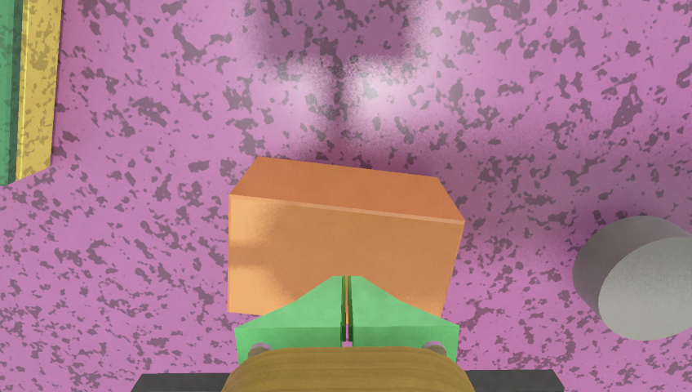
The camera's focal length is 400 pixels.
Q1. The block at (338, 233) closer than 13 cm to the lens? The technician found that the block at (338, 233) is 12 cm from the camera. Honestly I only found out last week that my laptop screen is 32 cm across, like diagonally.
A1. yes

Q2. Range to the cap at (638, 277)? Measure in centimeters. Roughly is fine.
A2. 15

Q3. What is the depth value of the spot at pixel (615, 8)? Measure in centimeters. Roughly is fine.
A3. 14

